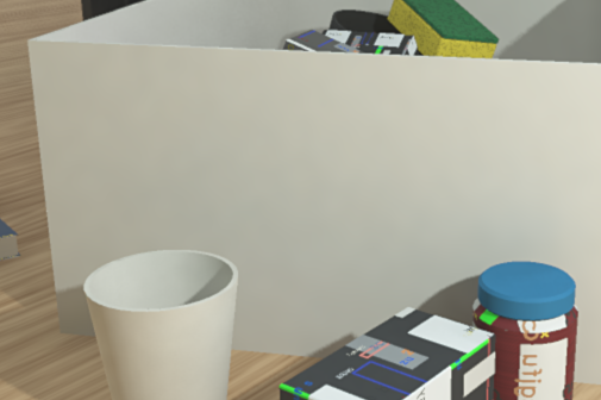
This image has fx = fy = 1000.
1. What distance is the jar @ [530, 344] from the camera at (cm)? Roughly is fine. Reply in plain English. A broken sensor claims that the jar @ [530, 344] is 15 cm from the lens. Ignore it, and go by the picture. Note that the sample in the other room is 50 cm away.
It's 58 cm away.
